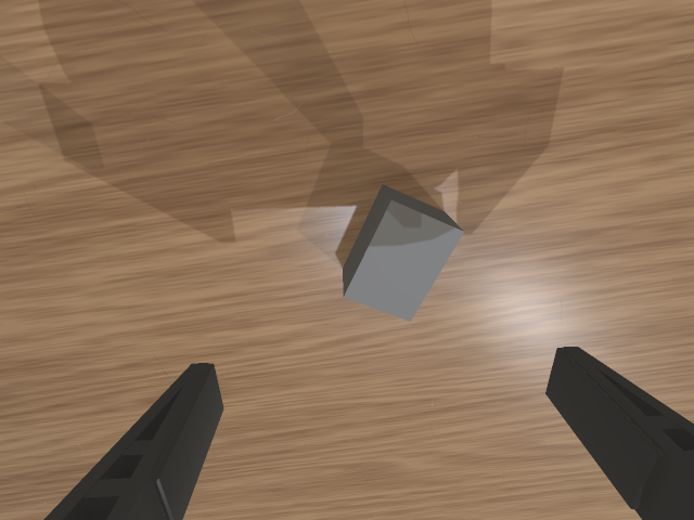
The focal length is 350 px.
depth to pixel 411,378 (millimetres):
175
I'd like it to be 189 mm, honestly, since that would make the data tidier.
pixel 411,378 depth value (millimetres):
175
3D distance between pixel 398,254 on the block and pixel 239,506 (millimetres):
196
